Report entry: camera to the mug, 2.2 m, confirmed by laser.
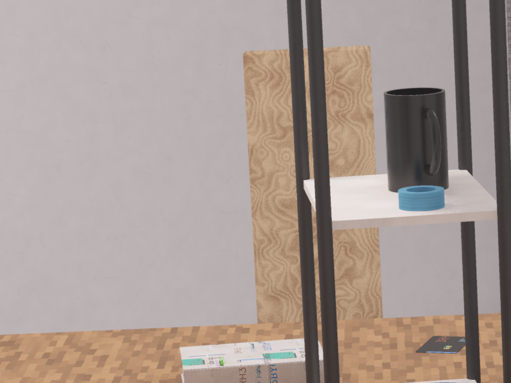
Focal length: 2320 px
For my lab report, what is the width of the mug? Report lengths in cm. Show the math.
Distance from the camera = 220.0 cm (your figure)
Opposite edges: (386, 141), (446, 138)
Span in pixels = sqrt((446 - 386)^2 + (141 - 138)^2) = 60 px
True span = distance from the camera * span in pixels / focal length = 220.0 * 60 / 2320 = 5.7 cm
